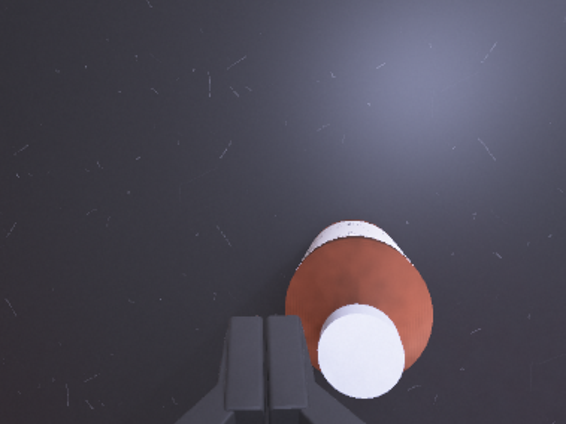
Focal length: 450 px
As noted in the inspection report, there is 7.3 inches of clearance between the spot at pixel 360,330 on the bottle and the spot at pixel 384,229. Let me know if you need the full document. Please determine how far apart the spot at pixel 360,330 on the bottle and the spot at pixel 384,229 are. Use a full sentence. Measured point to point, the spot at pixel 360,330 on the bottle and the spot at pixel 384,229 are 7.3 inches apart.
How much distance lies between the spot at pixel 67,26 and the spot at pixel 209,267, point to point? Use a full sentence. Taking depth into account, the spot at pixel 67,26 and the spot at pixel 209,267 are 9.3 inches apart.
